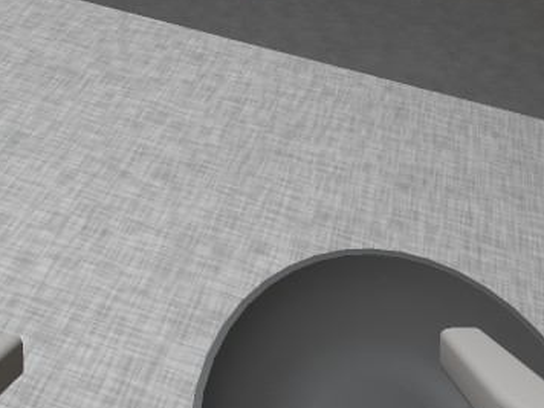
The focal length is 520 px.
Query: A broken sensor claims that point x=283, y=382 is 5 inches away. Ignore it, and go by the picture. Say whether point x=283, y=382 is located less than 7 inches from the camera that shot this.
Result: No.
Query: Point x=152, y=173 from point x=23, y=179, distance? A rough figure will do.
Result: 3 inches.
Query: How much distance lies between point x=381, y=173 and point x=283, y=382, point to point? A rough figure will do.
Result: 6 inches.
